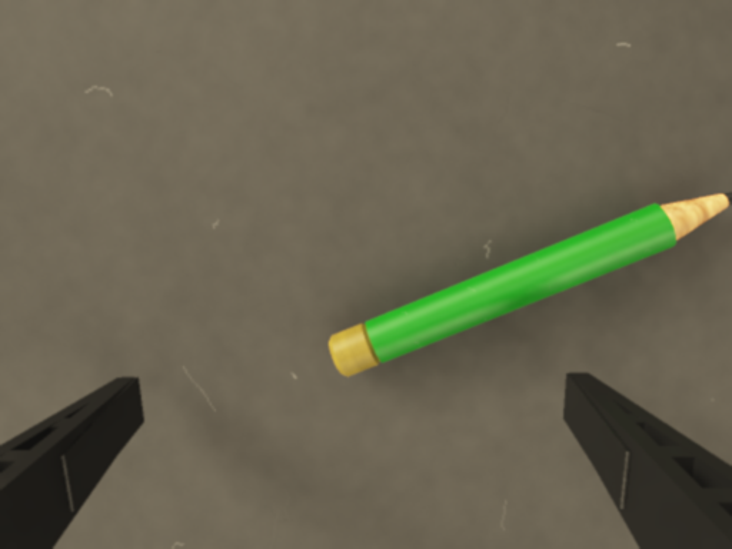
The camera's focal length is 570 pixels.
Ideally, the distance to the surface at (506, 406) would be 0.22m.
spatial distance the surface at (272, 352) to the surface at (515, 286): 0.058m
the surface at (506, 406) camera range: 0.137m
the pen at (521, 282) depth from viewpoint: 0.12m
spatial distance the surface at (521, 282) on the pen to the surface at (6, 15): 0.121m
